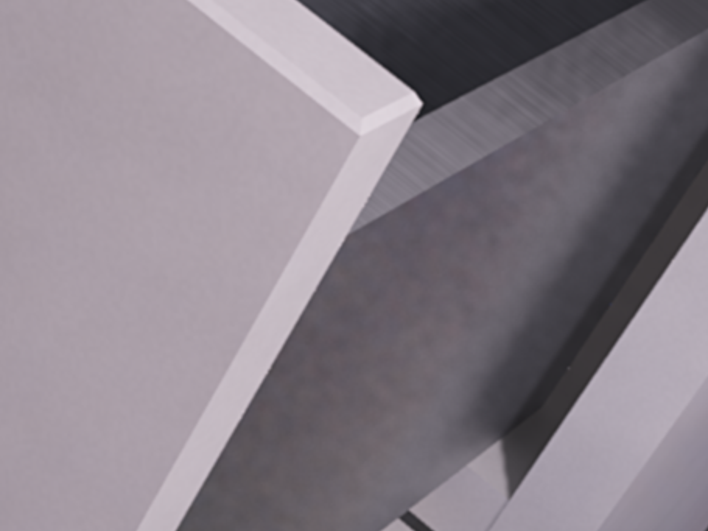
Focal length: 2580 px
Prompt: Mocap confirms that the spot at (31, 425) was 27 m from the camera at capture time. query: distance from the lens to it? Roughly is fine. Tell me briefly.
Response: Roughly 27 centimeters. The 27 m figure must have the wrong number or unit.

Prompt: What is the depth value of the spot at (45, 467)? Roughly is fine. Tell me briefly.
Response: Somewhere near 27 centimeters.

